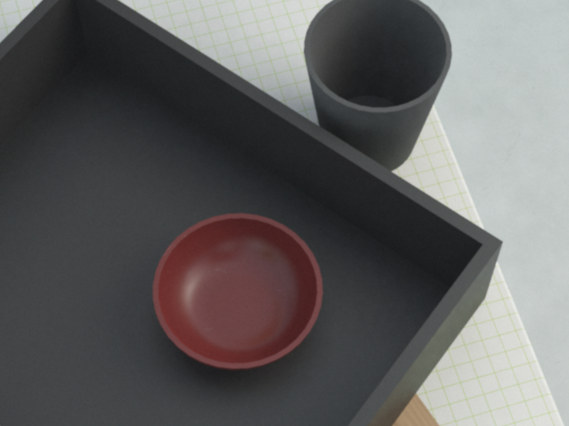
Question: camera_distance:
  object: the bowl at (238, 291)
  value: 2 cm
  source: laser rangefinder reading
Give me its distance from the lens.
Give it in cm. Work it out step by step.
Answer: 2 cm can't be right, so I'll go by the picture.
Real size: about 9.4 cm
Edges: (153, 291), (322, 291)
Size in the image = 322 - 153 = 169 px
Focal length: about 1450 px
Distance = focal length * real size / size in the image = 1450 * 9.4 / 169 = 80.7 cm
